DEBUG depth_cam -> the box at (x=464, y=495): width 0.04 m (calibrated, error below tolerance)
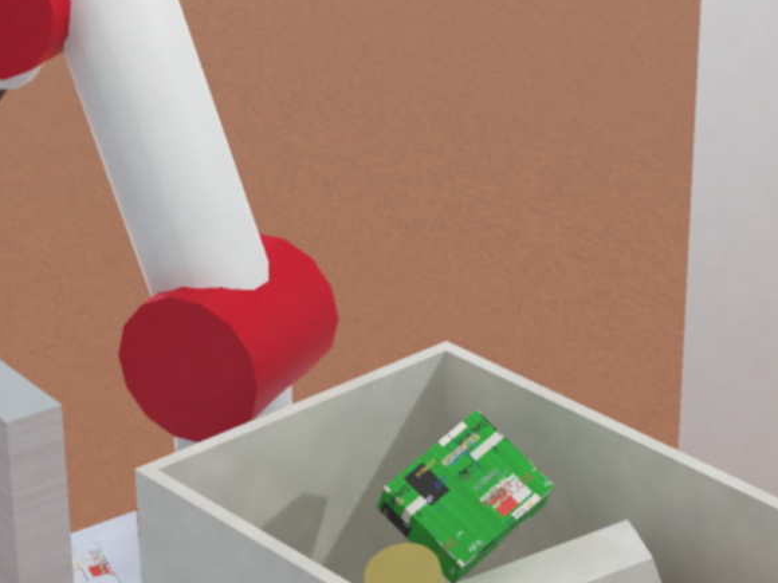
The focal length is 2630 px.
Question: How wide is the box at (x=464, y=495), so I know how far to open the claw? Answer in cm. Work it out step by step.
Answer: Actual span ≈ 4.0 cm (from the question)
There's nothing to calculate: the width is 4.0 cm.
